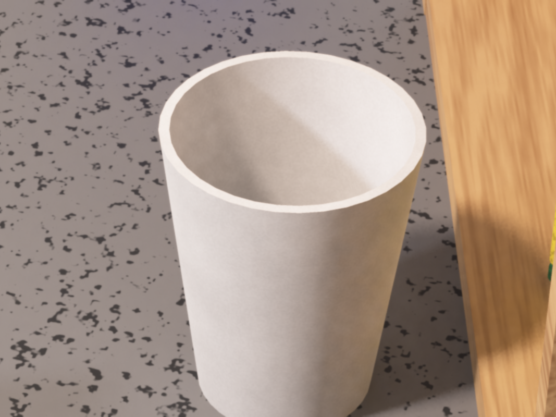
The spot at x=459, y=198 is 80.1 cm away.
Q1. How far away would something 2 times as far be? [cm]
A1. Going by the figure you gave, it's 160.2 cm.

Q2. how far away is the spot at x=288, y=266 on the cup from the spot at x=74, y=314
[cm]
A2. I get 11.2 cm.

